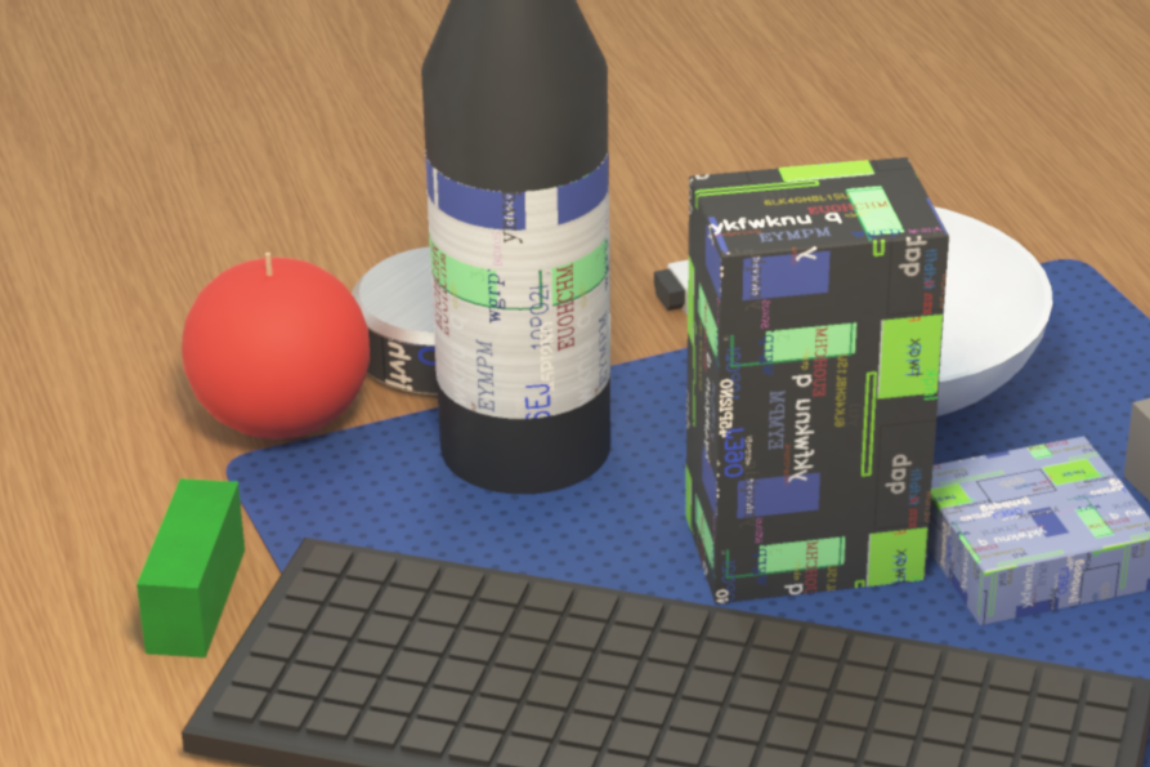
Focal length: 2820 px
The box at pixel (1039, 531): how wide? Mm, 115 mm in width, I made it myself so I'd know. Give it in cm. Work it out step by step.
Real size ≈ 11.5 cm (from the question)
Answer: 11.5 cm
